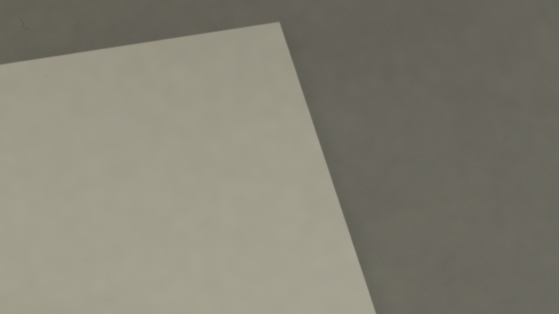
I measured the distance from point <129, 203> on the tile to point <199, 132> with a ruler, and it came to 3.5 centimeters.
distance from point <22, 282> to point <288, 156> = 9 centimeters.
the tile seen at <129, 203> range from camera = 57 centimeters.
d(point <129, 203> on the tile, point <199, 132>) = 3.5 centimeters.
